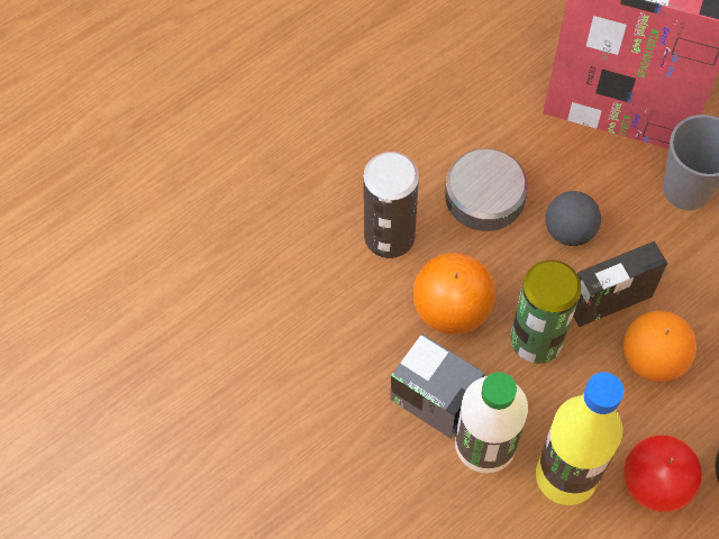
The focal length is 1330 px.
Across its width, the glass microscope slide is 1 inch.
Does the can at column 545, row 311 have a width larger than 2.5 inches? no
